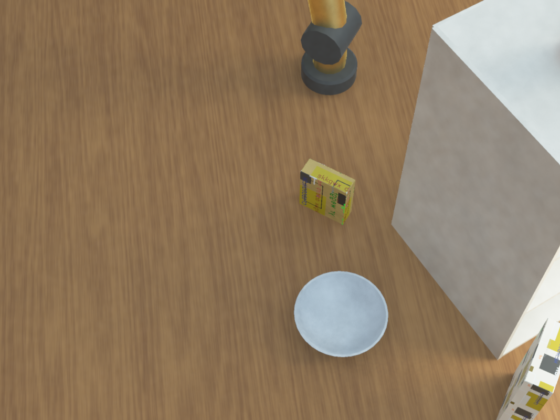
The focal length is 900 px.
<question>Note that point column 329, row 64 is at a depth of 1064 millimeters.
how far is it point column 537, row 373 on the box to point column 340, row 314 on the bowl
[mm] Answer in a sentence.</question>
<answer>It comes to 234 millimeters.</answer>
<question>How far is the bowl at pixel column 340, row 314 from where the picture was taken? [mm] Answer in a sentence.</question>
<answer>It's 939 millimeters away.</answer>
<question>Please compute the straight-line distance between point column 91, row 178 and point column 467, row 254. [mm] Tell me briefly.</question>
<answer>438 millimeters</answer>
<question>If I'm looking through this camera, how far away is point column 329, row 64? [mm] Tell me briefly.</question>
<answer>Depth: 1064 millimeters.</answer>
